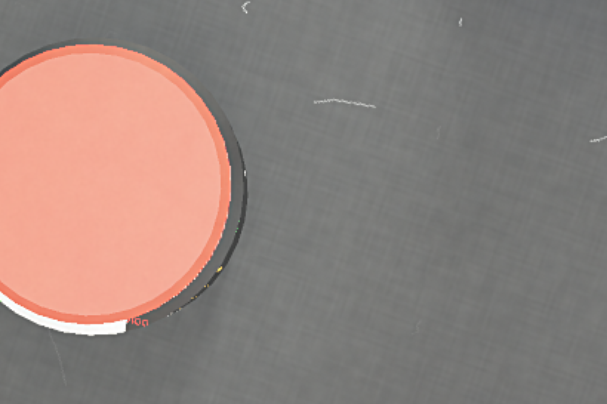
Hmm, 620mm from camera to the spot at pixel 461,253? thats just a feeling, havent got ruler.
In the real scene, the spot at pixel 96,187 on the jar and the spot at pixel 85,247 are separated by 13mm, point to point.
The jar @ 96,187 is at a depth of 761mm.
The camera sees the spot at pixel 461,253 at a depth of 861mm.
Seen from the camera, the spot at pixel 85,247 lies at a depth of 761mm.
